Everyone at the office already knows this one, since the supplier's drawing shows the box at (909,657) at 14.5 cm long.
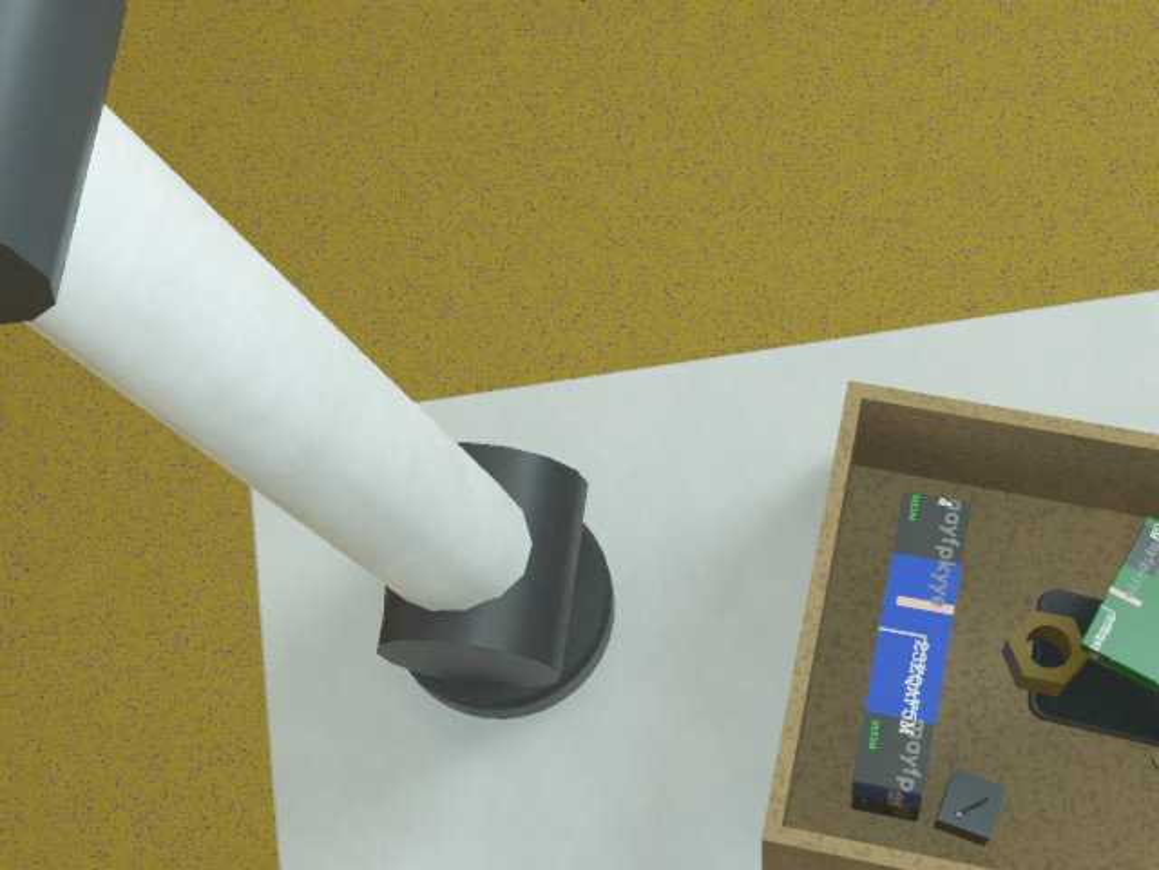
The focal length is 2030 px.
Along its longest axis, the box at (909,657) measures 14.5 cm.
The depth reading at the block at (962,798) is 91.5 cm.
